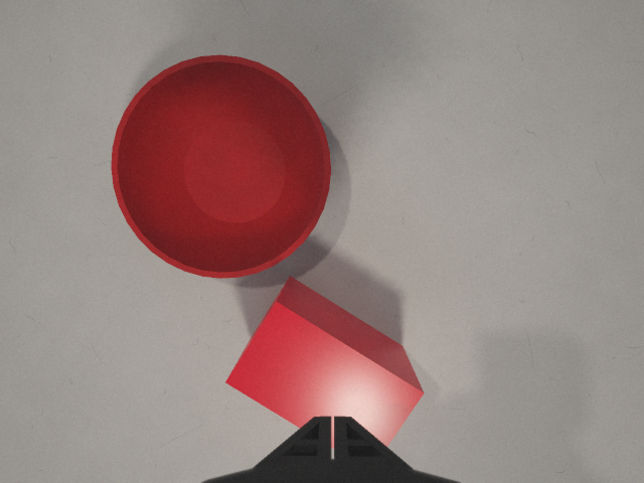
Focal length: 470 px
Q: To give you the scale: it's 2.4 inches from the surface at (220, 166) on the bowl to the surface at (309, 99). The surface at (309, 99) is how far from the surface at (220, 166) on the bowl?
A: 2.4 inches.
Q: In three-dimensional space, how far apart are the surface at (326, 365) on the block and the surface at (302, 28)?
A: 6.9 inches.
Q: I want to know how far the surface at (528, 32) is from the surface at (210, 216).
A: 7.8 inches.
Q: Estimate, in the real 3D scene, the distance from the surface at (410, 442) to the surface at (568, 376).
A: 3.9 inches.
